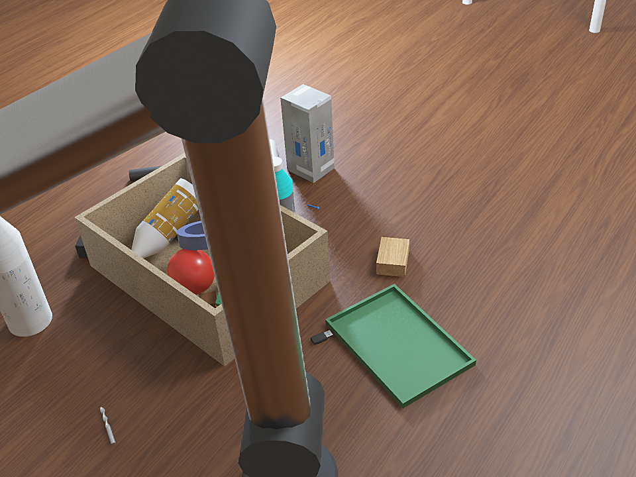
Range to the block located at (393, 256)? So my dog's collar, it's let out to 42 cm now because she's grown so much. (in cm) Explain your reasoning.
Actual size ≈ 5.4 cm
Opposite edges: (378, 255), (407, 258)
Apparent size = √((407 − 378)² + (258 − 255)²) = 29 px
Focal length ≈ 770 px
Distance = focal length × actual size / apparent size = 770 × 5.4 / 29 = 143.4 cm
